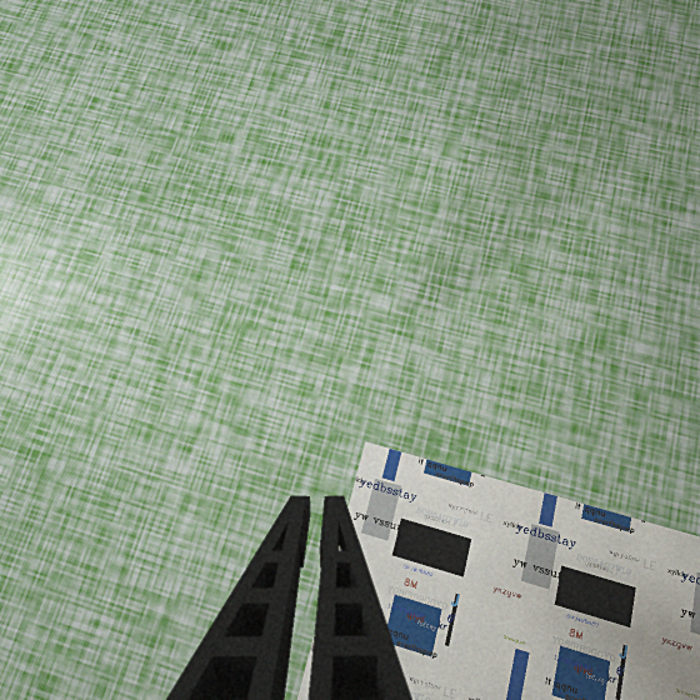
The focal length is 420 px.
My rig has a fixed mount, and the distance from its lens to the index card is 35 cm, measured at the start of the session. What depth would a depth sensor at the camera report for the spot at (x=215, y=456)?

16.7 cm or so.

